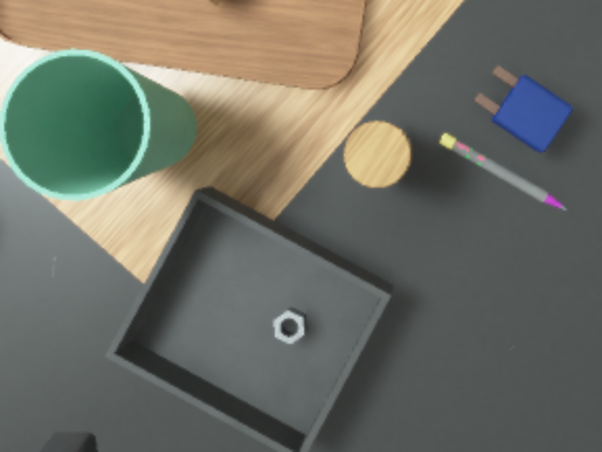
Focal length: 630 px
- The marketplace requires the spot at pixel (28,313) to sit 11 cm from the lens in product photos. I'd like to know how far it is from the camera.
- The camera sees the spot at pixel (28,313) at a depth of 49.2 cm.
